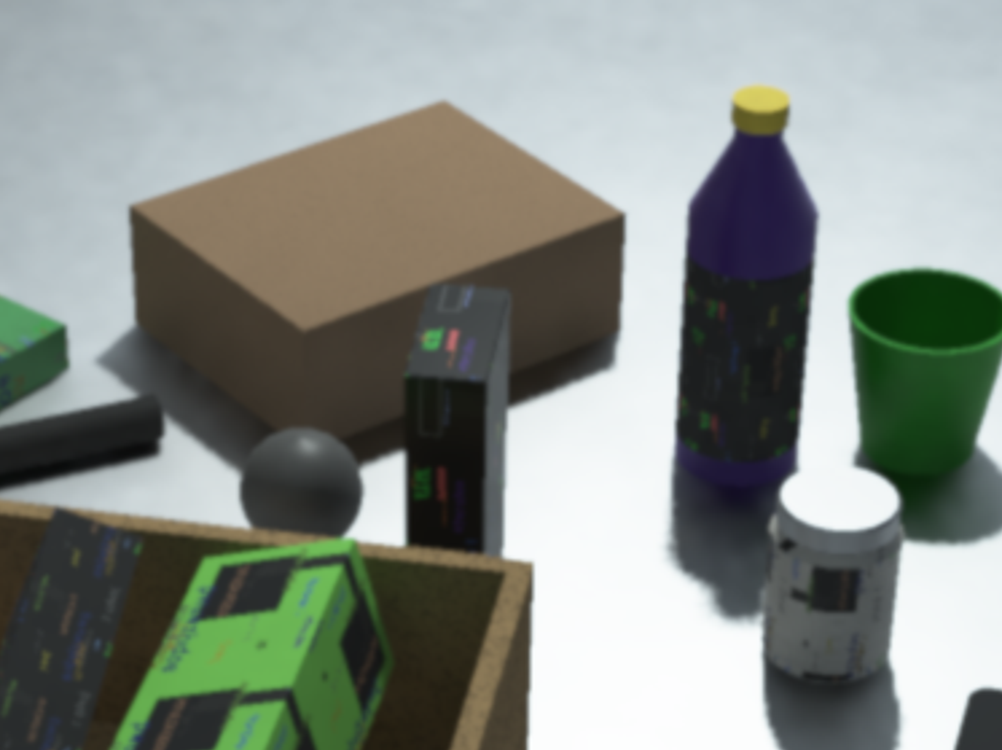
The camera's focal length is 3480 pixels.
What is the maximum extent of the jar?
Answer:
0.11 m
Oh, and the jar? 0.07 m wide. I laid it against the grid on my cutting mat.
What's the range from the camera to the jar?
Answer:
1.84 m
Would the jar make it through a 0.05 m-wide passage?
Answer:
no
